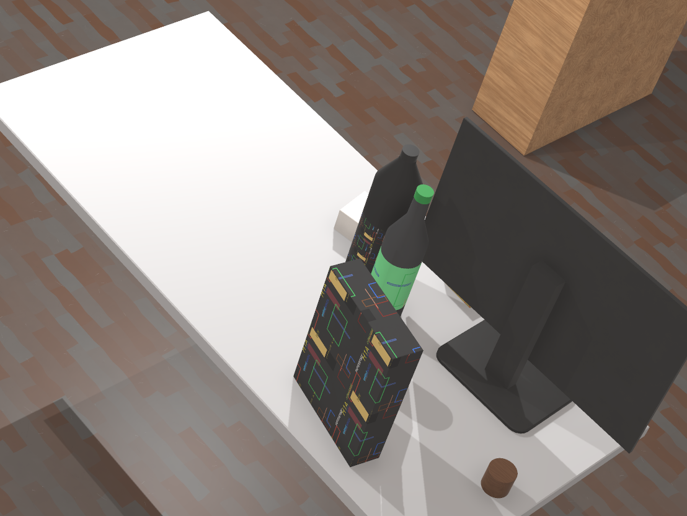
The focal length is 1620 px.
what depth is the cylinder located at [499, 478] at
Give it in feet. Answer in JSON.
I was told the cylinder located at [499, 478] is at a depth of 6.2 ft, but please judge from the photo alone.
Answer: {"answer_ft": 8.7}
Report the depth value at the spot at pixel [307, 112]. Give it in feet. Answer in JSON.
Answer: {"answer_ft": 10.6}
